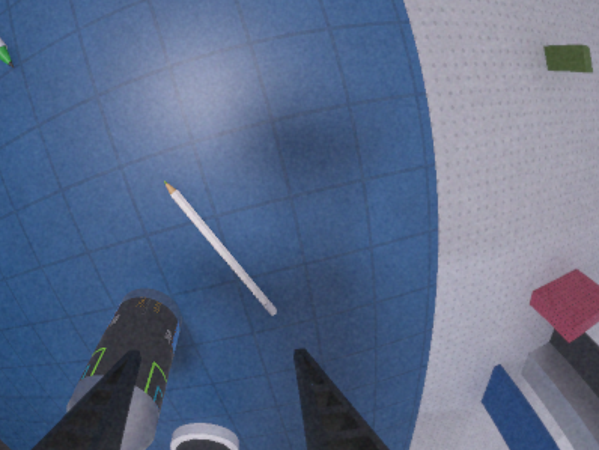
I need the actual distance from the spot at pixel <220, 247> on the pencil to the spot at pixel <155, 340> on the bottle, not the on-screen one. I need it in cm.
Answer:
About 8.8cm.
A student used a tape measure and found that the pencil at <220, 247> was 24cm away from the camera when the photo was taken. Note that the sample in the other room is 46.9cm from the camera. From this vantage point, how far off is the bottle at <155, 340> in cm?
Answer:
About 20cm.
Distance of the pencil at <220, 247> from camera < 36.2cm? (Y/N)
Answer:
Y.
